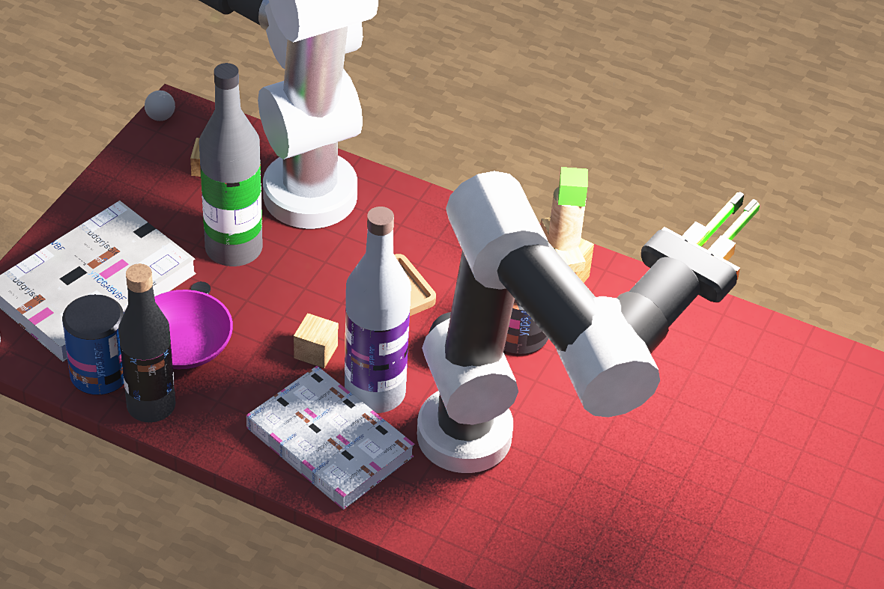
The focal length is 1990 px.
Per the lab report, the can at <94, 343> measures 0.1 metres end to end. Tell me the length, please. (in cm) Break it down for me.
Real size = 10.0 cm (as stated)
Answer: 10.0 cm
